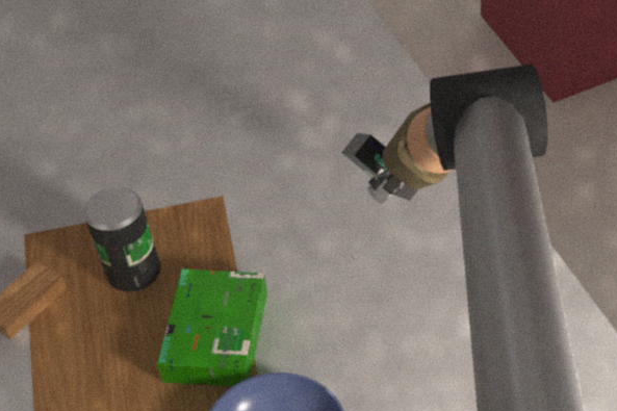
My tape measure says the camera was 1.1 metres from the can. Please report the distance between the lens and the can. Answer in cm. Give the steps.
Depth ≈ 110.0 cm (given)
Answer: 110.0 cm
